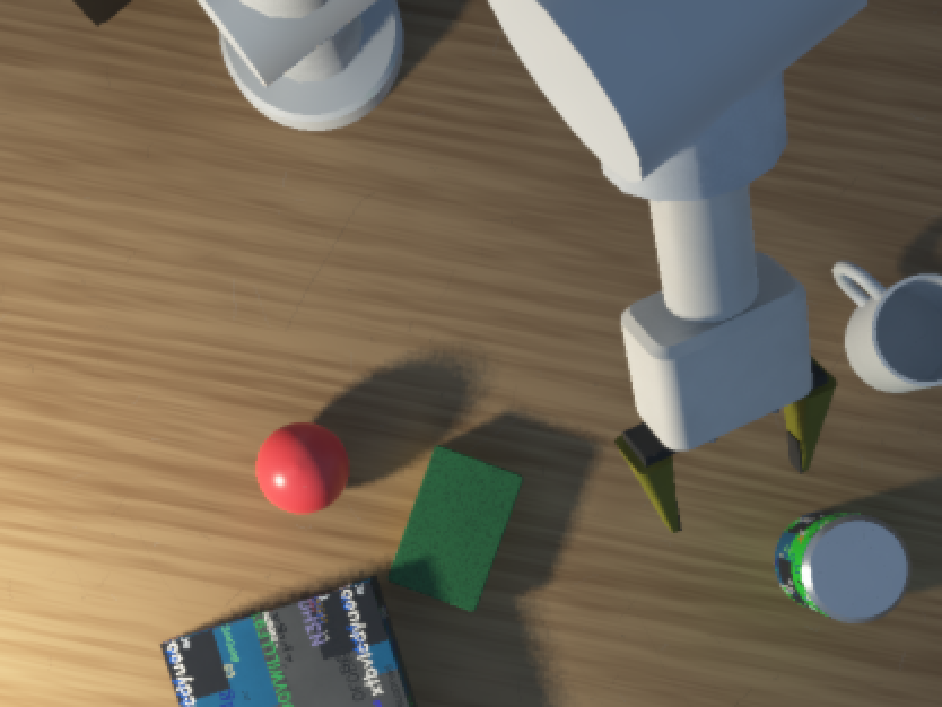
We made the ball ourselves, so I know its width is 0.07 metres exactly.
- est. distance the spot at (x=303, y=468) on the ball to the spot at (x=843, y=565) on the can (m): 0.42
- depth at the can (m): 1.09
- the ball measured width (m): 0.07
